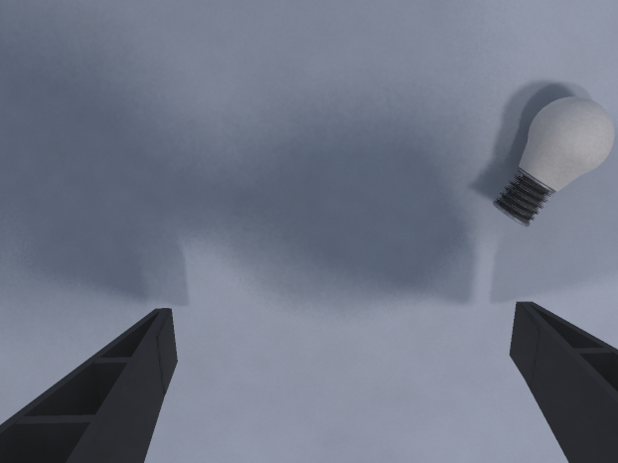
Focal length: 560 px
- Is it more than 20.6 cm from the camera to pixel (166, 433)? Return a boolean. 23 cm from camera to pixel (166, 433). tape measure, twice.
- True
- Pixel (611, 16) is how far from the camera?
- ~17 cm
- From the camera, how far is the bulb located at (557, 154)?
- ~16.4 cm
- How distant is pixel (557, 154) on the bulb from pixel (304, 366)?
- ~11.9 cm
